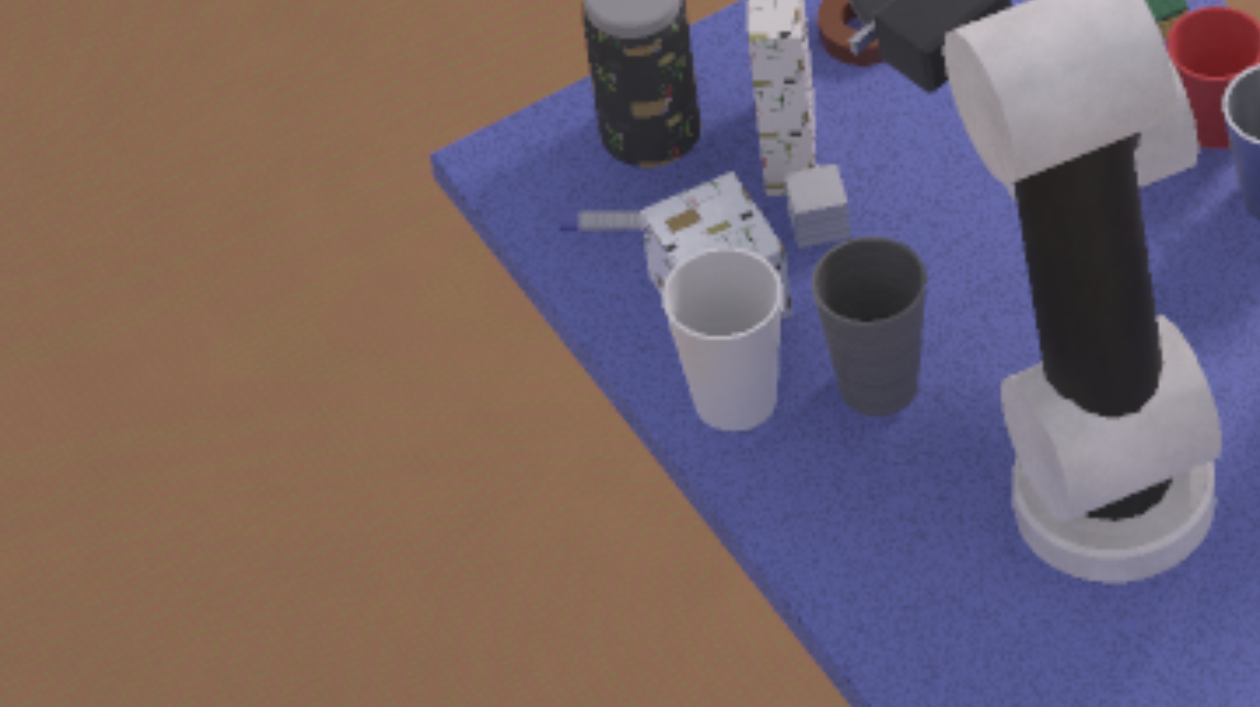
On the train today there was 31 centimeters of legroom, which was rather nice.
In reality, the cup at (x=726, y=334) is 7 centimeters wide.
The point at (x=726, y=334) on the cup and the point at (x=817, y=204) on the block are 13 centimeters apart.
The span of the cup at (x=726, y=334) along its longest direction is 12 centimeters.
